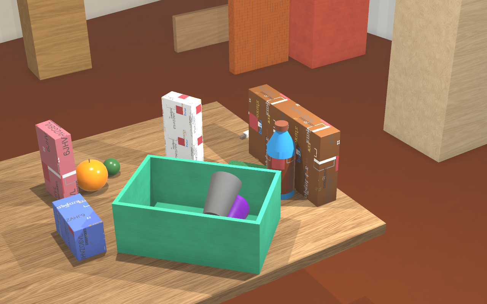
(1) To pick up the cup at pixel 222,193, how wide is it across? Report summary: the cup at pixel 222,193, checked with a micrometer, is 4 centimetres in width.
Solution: 4 centimetres
